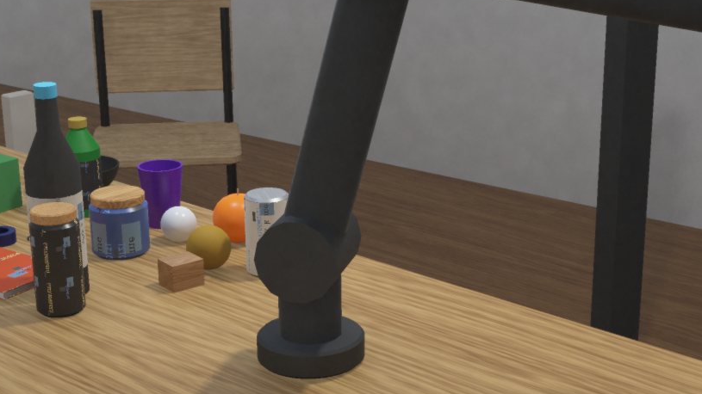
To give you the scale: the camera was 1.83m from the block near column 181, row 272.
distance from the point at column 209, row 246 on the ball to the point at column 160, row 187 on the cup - 0.23m
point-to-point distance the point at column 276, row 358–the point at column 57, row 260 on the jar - 0.36m
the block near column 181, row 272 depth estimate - 1.83m
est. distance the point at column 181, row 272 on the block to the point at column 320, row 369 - 0.36m
